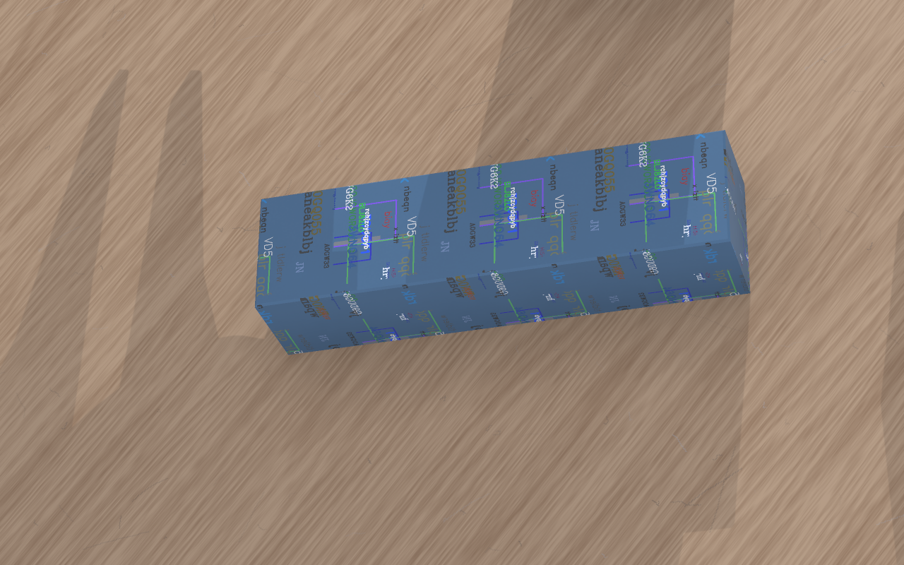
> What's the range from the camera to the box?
I'd say 37.3 inches.
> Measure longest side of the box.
It's about 7.1 inches long.
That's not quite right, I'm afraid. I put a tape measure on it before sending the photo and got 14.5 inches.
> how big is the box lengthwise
14.5 inches.
